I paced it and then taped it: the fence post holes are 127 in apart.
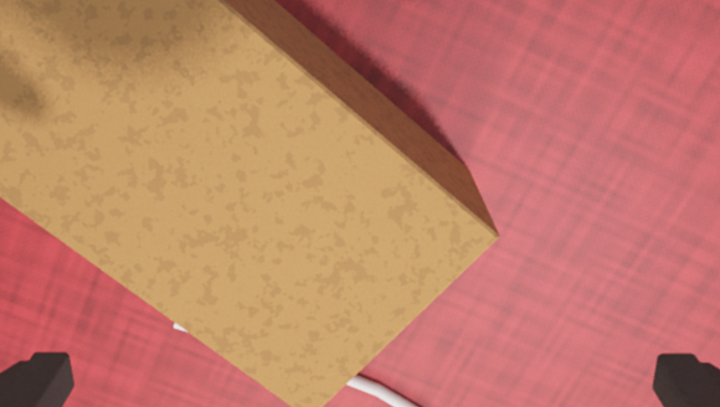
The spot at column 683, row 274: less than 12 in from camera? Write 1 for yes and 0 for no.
1
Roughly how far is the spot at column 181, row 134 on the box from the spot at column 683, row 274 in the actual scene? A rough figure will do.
The direct distance between the spot at column 181, row 134 on the box and the spot at column 683, row 274 works out to 7 in.
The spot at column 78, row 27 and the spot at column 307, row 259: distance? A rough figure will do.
As the crow flies, the spot at column 78, row 27 to the spot at column 307, row 259 is 3 in.
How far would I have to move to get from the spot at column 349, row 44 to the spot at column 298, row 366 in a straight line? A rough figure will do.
The distance from the spot at column 349, row 44 to the spot at column 298, row 366 is 4 in.
